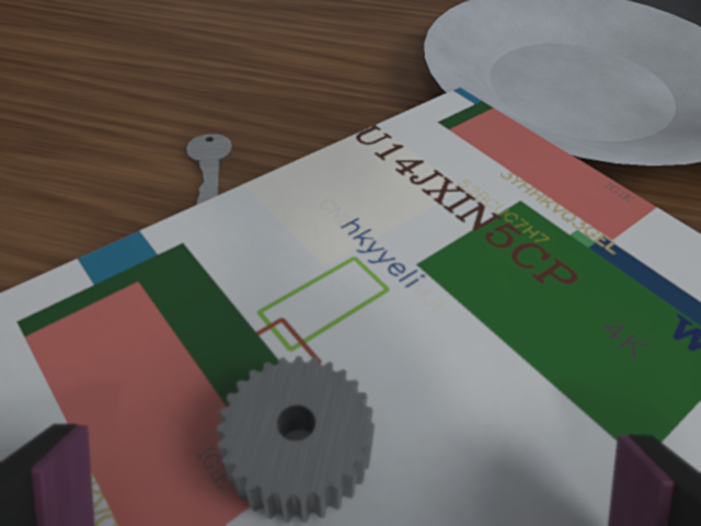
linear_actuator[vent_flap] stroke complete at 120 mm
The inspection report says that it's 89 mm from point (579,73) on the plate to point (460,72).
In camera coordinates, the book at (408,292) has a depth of 204 mm.
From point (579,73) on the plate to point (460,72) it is 89 mm.
